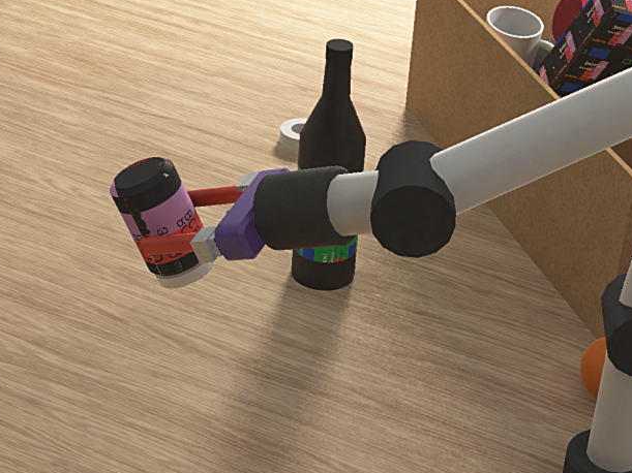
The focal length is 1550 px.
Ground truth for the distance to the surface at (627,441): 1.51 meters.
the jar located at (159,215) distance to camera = 1.41 meters
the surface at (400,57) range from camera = 2.37 meters
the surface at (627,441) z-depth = 1.51 meters
